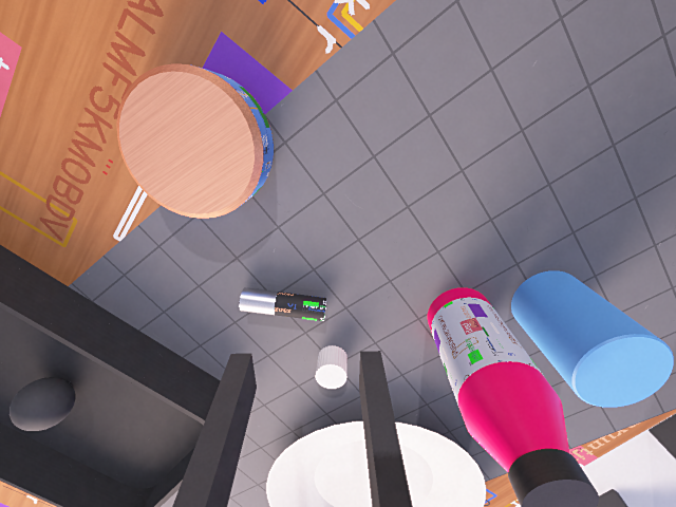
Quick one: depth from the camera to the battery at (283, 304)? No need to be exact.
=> 0.24 m
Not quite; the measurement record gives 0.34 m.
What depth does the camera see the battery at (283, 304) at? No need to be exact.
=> 0.34 m
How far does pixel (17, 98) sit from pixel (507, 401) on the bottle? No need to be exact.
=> 0.48 m
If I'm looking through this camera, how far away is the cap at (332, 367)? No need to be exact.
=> 0.36 m
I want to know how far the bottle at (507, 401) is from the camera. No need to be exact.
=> 0.22 m
